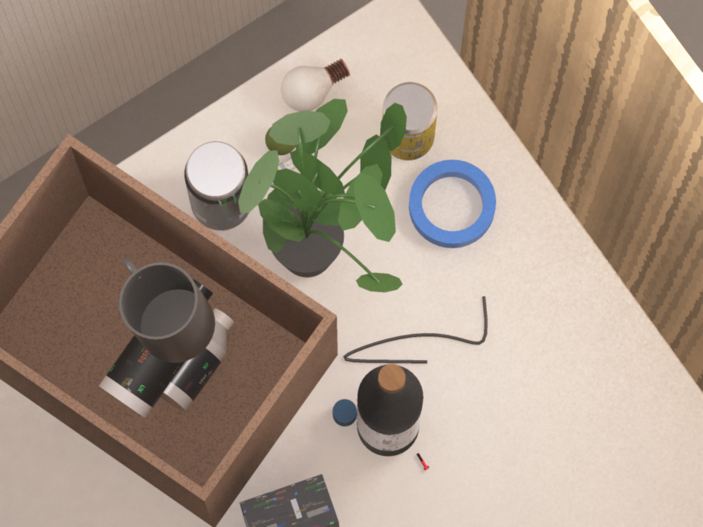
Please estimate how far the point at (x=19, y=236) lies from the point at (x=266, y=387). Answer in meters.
0.4 metres
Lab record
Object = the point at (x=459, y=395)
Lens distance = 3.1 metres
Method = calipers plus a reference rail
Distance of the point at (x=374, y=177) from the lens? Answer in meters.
2.9 metres
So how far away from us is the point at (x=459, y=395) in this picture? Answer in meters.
3.1 metres
